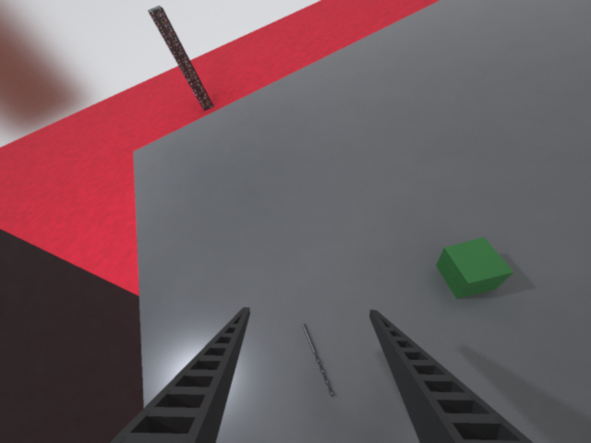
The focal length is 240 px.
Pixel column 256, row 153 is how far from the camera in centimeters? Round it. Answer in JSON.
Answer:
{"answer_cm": 43}
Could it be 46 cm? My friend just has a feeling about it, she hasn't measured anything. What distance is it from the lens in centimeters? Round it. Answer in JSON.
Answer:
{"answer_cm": 43}
